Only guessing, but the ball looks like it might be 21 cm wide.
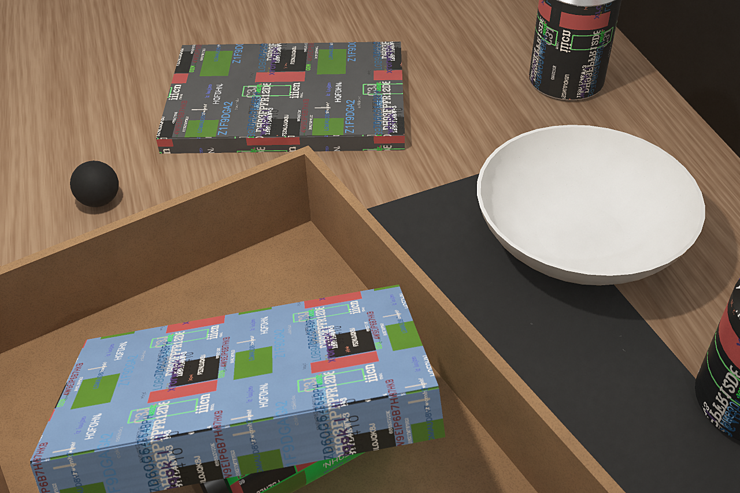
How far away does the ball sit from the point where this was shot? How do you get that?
Physical span ≈ 3.9 cm
Endpoints: (70, 183), (118, 183)
Span in pixels = 118 − 70 = 48 px
Focal length ≈ 860 px
Distance from the camera = focal length × physical span / span in pixels = 860 × 3.9 / 48 = 69.9 cm
